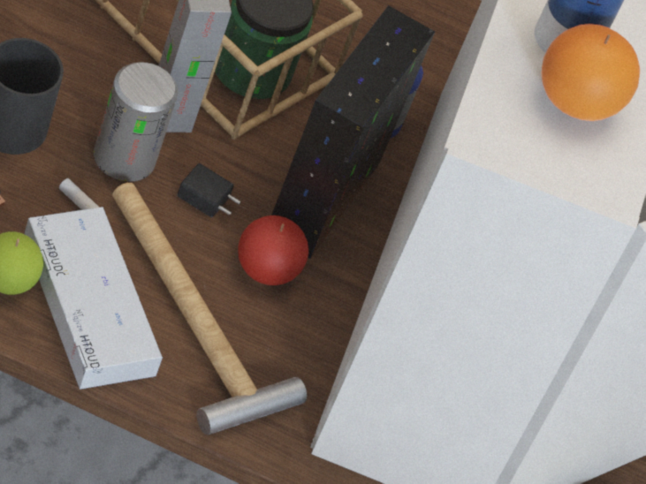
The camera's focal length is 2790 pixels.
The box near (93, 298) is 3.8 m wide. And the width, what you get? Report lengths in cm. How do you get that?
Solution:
3.8 m can't be right, so I'll go by the picture.
Distance from the camera ≈ 276.1 cm
Edge pixels: (51, 312), (132, 282)
Span in the image = √((132 - 51)² + (312 - 282)²) = 86 px
Physical span = distance from the camera × span in the image / focal length = 276.1 × 86 / 2790 = 8.5 cm
